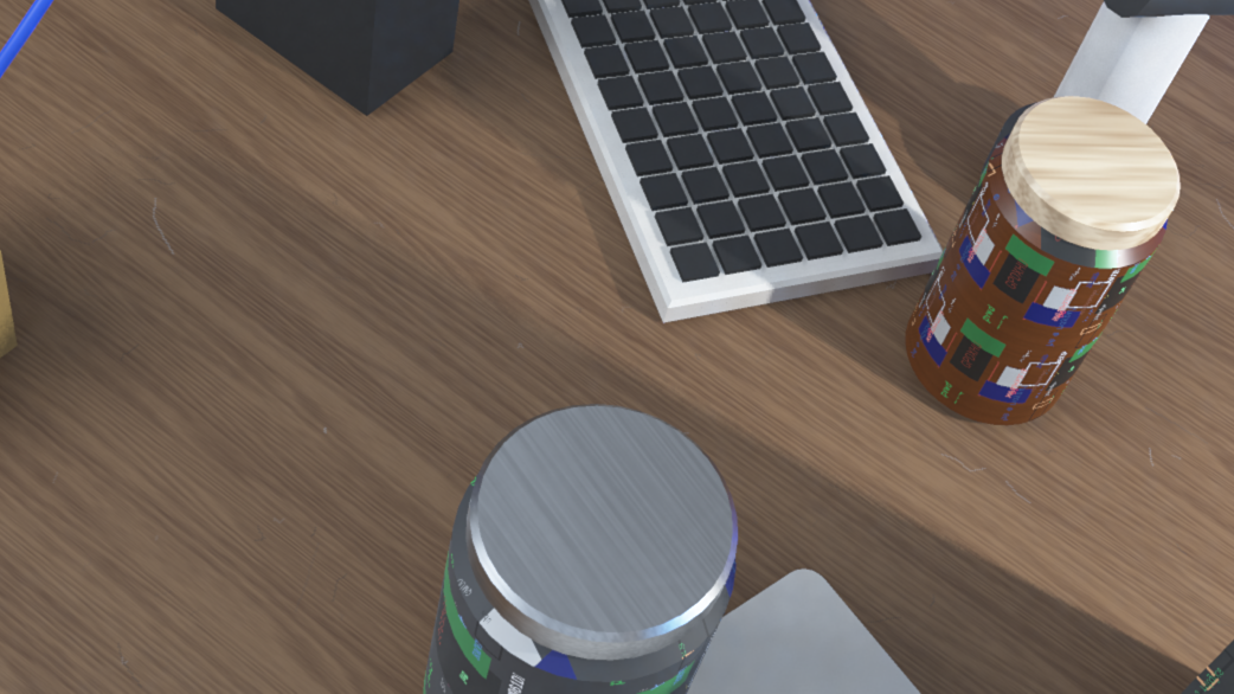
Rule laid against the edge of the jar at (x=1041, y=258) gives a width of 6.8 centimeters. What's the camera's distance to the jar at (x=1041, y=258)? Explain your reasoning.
Actual size = 6.8 cm (given)
Opposite edges: (958, 220), (1120, 301)
Size in the image = sqrt((1120 - 958)^2 + (301 - 220)^2) = 181 px
Focal length ≈ 1740 px
Depth = focal length * actual size / size in the image = 1740 * 6.8 / 181 = 65.4 cm
